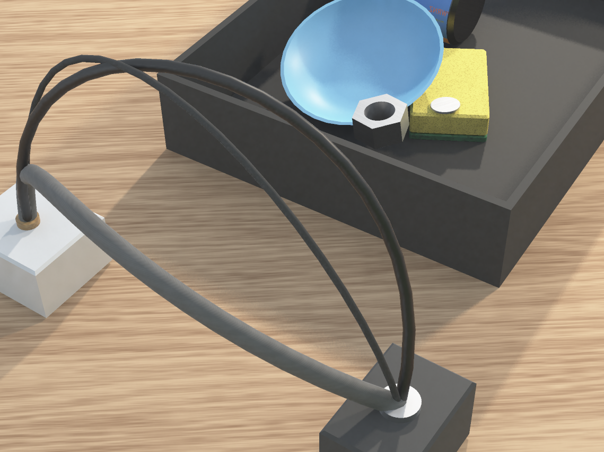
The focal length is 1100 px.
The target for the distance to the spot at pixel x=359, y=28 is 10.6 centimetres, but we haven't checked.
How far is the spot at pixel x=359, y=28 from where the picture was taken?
In camera coordinates, the spot at pixel x=359, y=28 has a depth of 95.8 centimetres.

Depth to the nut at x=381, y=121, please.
The camera is separated from the nut at x=381, y=121 by 84.3 centimetres.

